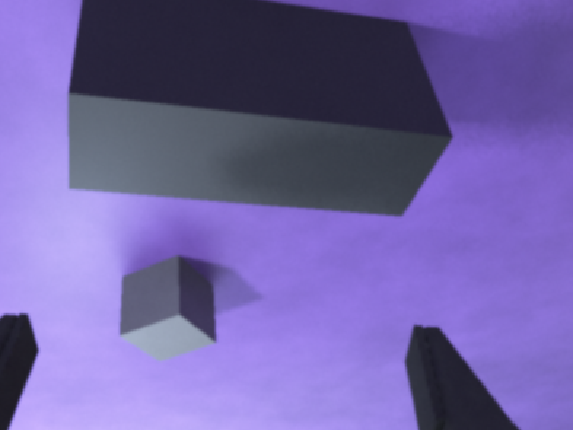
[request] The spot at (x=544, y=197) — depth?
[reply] 0.34 m
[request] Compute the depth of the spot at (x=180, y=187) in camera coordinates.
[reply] 0.2 m
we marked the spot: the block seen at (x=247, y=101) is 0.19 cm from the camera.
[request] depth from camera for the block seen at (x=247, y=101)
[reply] 0.19 cm can't be right. It looks like about 0.19 m.
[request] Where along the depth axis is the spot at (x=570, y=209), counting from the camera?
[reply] 0.35 m
